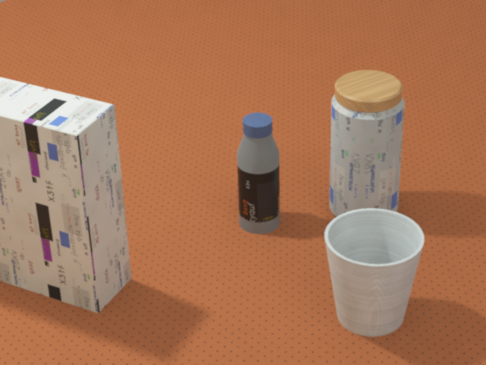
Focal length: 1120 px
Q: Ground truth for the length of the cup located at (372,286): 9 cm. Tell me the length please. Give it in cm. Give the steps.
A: Real size ~ 9.0 cm (as stated)
So the length is 9.0 cm.
